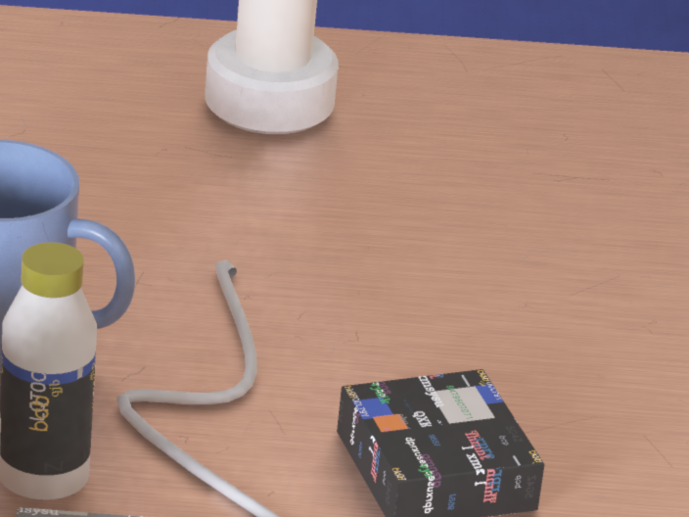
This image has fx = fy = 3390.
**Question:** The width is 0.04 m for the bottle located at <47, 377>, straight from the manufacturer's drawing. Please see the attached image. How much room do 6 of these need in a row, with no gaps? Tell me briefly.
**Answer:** That comes to 0.24 m.

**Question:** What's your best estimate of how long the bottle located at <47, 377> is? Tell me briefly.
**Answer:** It's 0.12 m long.

